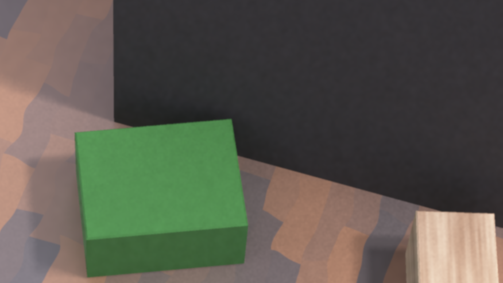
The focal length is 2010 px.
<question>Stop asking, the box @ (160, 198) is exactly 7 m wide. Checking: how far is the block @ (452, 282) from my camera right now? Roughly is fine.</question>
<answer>84 centimetres.</answer>
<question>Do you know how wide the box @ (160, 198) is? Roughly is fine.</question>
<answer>That 7 m doesn't fit this picture. I'd estimate 7 centimetres.</answer>
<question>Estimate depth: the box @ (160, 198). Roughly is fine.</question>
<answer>87 centimetres.</answer>
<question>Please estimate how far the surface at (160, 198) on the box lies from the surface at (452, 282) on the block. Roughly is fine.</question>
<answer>13 centimetres.</answer>
